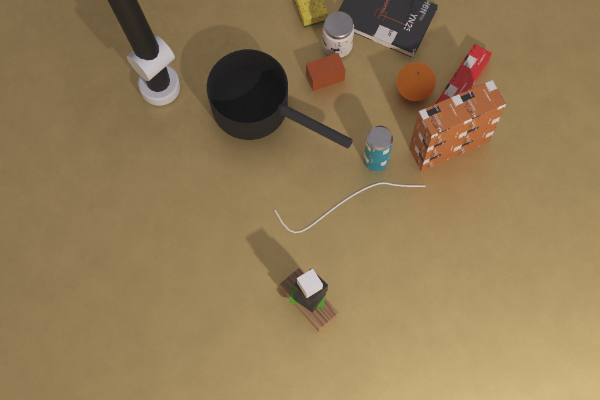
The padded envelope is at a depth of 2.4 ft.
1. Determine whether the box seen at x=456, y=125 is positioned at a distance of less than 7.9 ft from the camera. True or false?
True.
